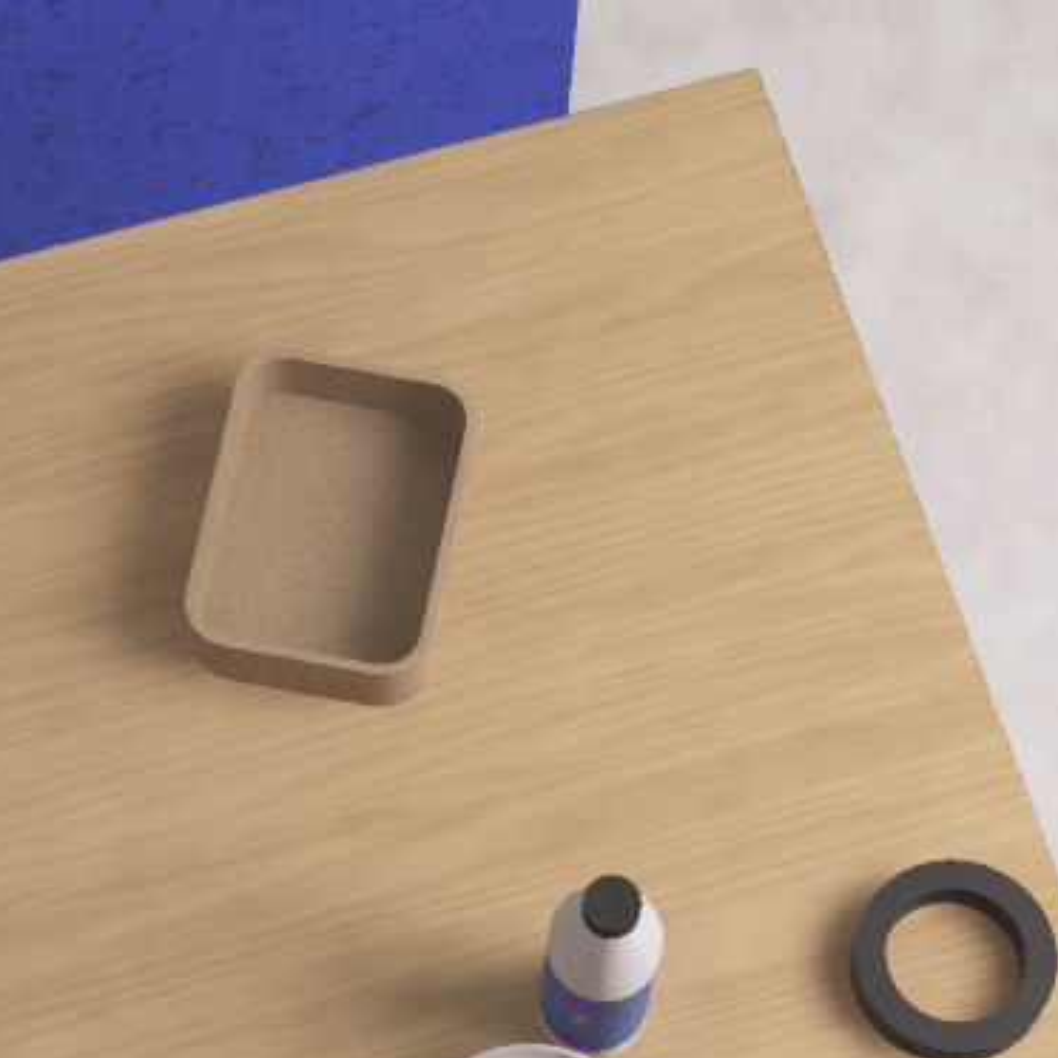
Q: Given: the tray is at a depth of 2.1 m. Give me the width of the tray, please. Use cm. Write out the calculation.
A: Distance from the camera = 210.0 cm, as given
Endpoints: (208, 500), (453, 553)
Span in pixels = sqrt((453 - 208)^2 + (553 - 500)^2) = 251 px
Focal length: about 3670 px
Actual span = distance from the camera * span in pixels / focal length = 210.0 * 251 / 3670 = 14.4 cm
